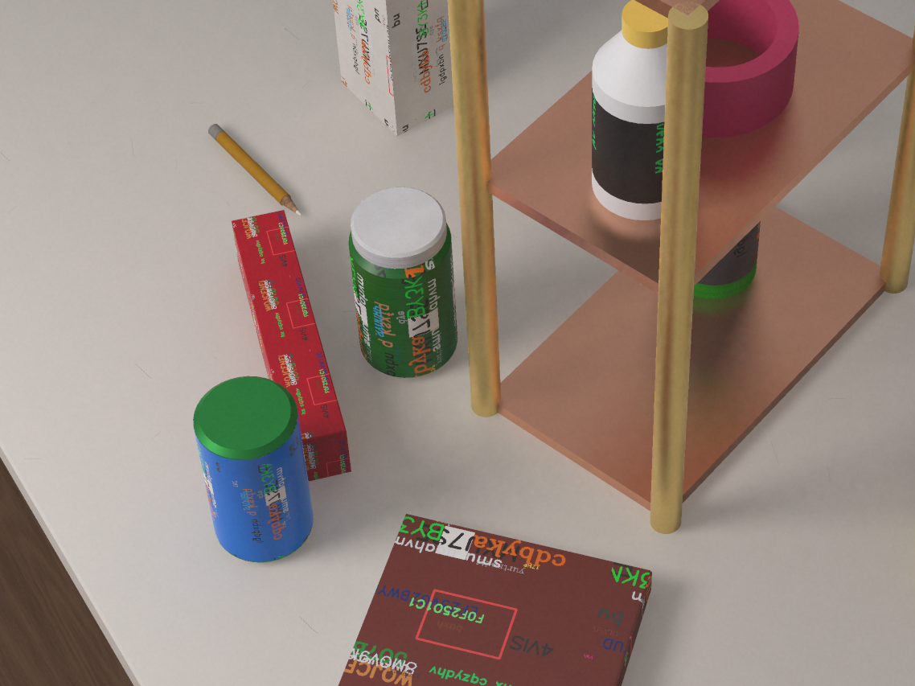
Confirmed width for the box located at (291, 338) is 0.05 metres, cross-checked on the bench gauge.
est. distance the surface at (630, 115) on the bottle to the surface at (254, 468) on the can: 0.41 metres
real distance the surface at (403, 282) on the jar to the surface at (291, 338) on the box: 0.12 metres
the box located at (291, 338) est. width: 0.05 metres
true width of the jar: 0.08 metres
